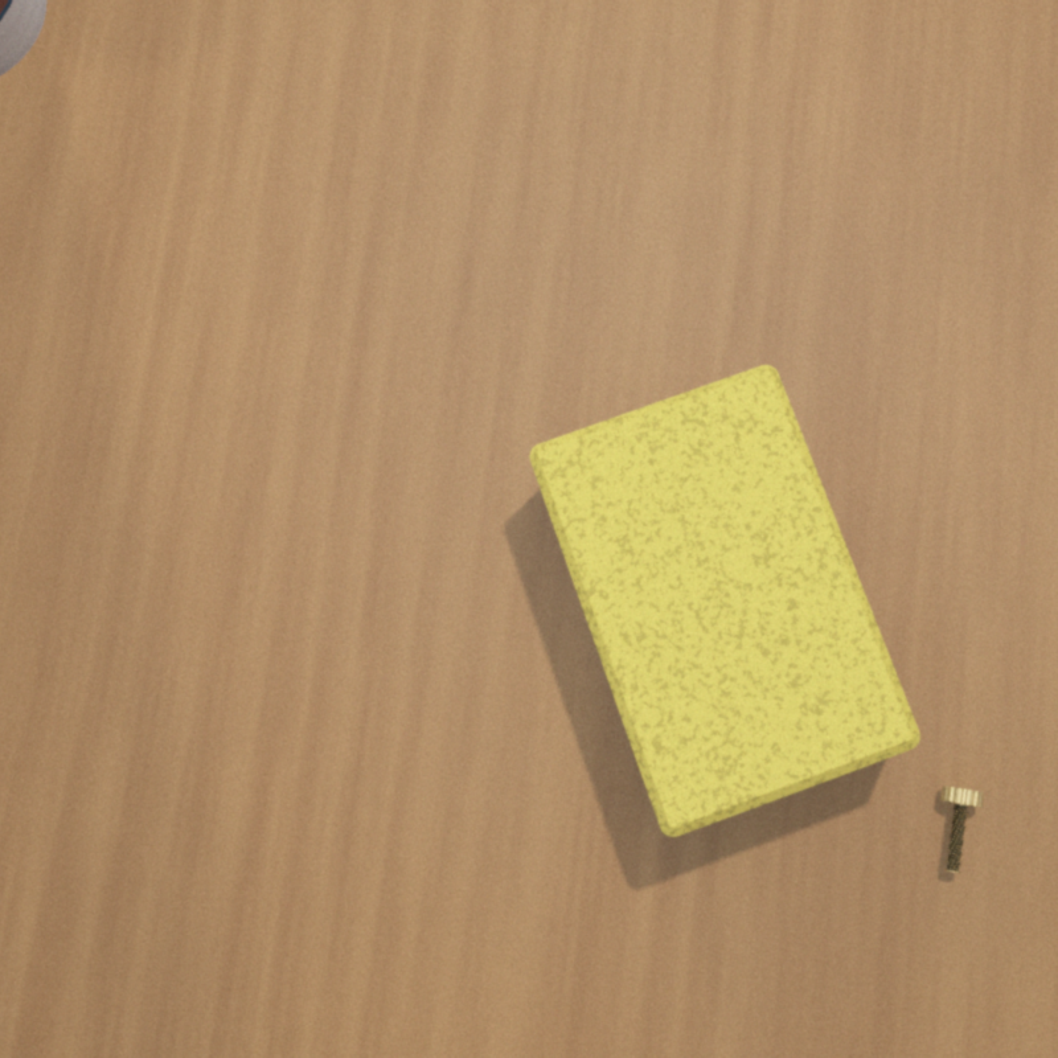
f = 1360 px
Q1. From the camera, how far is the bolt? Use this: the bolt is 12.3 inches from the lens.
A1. The answer is 12.3 inches.

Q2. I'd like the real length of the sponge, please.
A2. 3.5 inches.

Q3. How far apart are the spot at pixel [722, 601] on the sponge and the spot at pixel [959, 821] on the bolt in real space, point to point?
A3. I get 3.1 inches.

